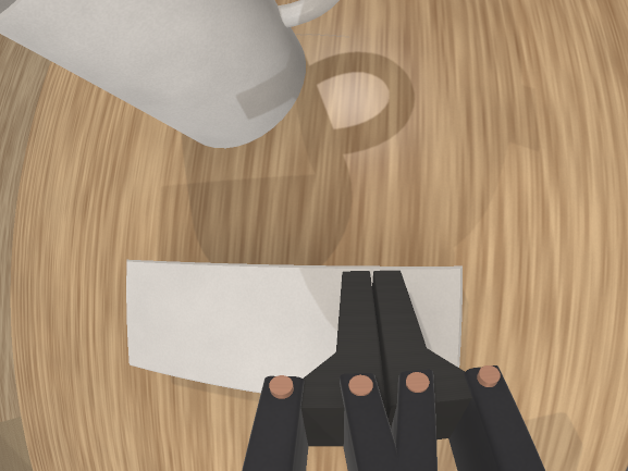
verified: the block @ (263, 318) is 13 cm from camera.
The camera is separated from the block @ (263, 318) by 13 cm.
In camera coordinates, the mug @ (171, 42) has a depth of 9.3 cm.
